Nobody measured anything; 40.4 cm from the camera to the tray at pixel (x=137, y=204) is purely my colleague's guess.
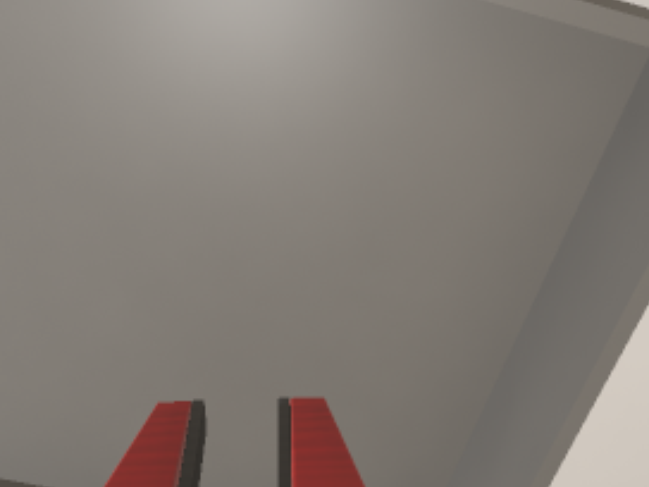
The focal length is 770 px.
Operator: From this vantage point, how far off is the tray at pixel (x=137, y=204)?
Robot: ~23.3 cm
